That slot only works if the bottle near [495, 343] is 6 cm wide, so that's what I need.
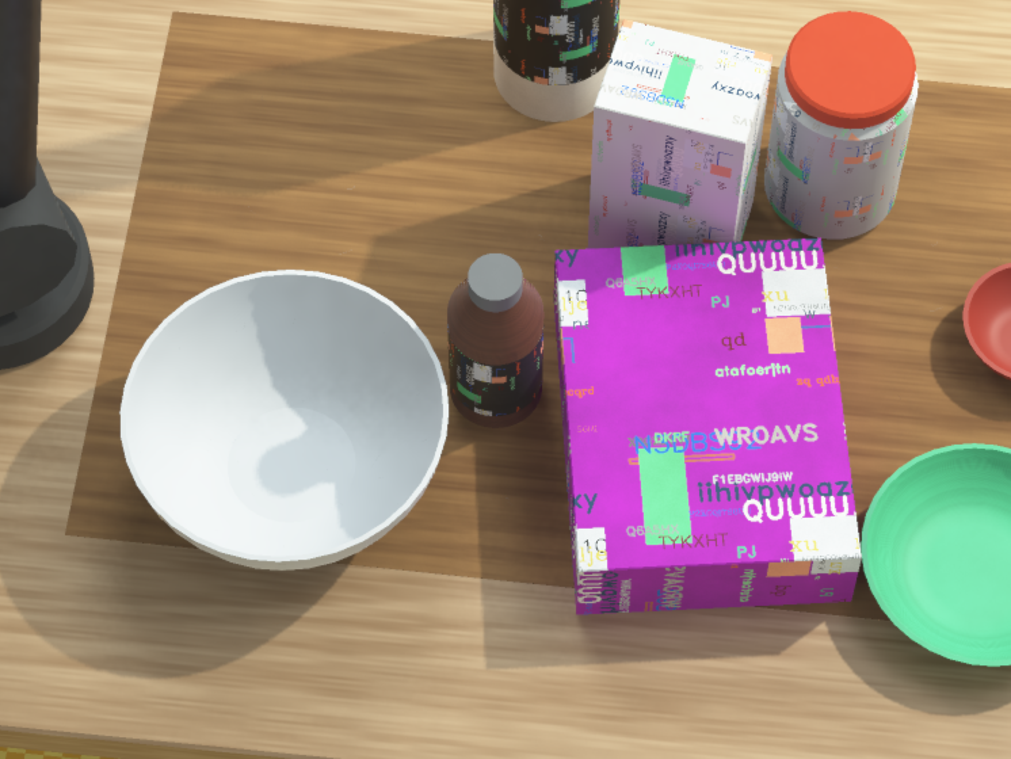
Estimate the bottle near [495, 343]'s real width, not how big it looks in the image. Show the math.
Distance from the camera ≈ 168.9 cm
Edge pixels: (449, 340), (542, 340)
Apparent span = 542 - 449 = 93 px
Focal length ≈ 3030 px
Real span = distance from the camera · apparent span / focal length = 168.9 · 93 / 3030 = 5.2 cm
